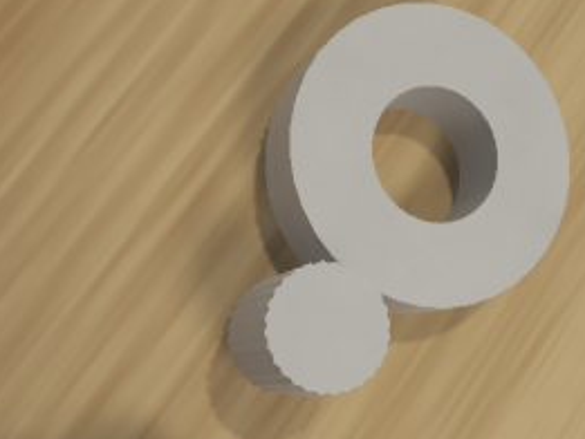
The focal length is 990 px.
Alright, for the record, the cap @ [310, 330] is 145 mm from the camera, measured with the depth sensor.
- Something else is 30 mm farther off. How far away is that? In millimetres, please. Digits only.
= 175
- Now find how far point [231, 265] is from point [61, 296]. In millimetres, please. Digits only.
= 29
